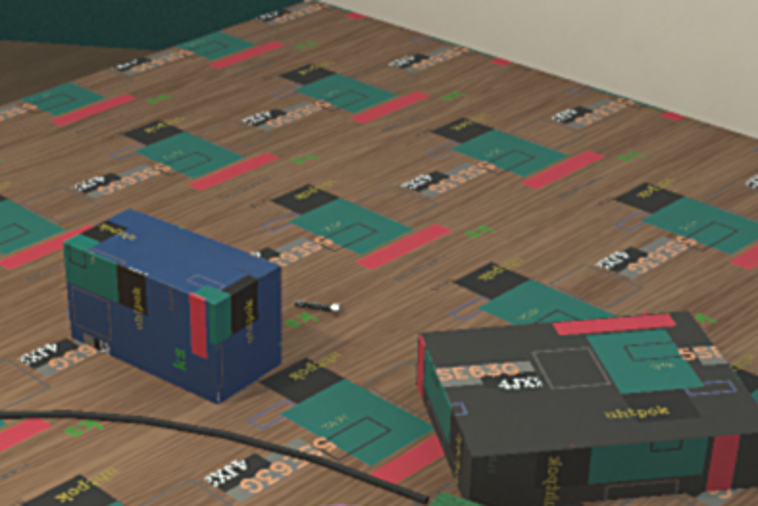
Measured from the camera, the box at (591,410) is 89.7 cm away.
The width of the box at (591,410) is 18.6 cm.
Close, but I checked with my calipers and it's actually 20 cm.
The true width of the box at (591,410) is 20 cm.
